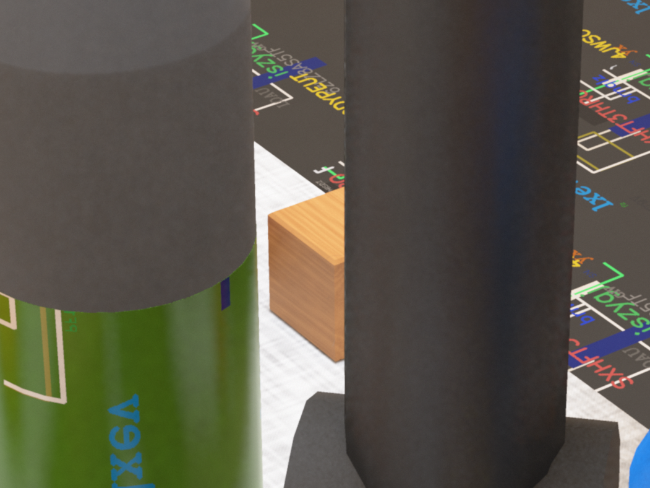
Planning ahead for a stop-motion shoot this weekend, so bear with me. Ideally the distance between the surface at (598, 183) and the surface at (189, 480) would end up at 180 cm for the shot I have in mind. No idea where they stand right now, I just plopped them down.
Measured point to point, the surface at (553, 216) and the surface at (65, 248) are 19 cm apart.
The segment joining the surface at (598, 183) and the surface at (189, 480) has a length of 207 cm.
